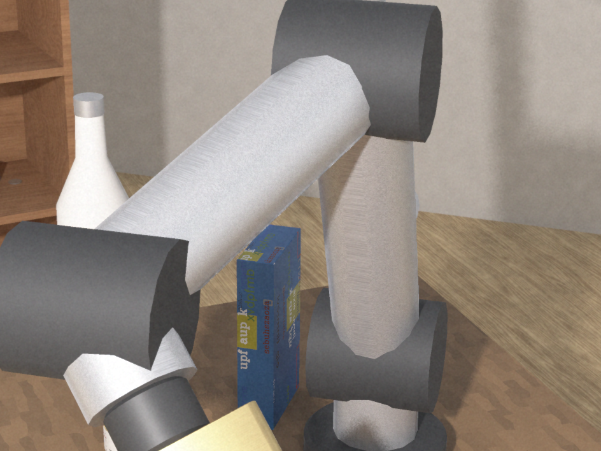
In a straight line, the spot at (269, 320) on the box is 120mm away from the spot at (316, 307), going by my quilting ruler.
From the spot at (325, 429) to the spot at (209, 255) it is 581mm.
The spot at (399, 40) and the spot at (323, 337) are 460mm apart.
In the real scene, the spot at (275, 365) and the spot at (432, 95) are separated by 537mm, point to point.
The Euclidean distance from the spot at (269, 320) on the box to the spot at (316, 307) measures 120mm.
